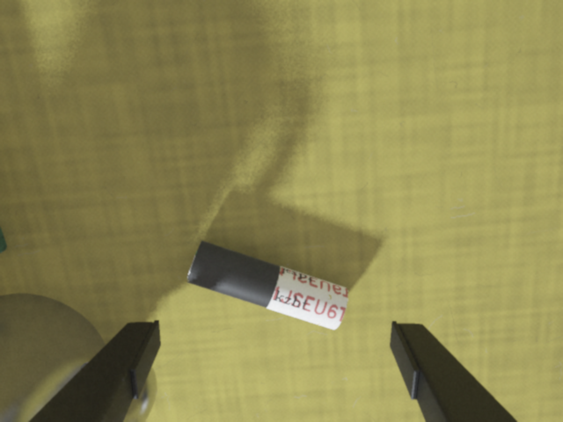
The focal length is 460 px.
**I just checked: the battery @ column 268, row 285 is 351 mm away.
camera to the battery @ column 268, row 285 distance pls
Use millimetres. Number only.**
351

